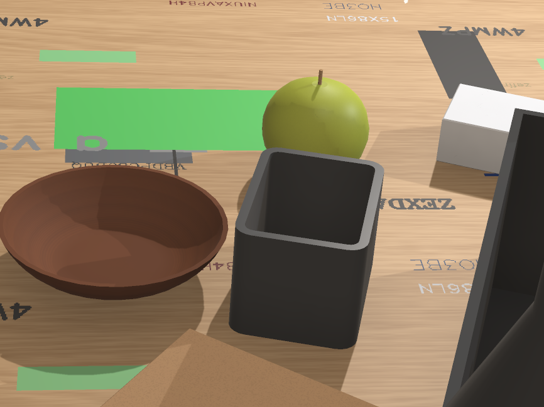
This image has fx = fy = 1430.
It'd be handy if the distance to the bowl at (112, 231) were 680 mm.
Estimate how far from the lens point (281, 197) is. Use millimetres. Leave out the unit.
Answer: 861
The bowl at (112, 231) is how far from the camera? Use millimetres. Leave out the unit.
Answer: 873
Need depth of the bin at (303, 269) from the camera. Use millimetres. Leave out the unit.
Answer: 770
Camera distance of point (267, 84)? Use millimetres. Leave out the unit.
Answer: 1068
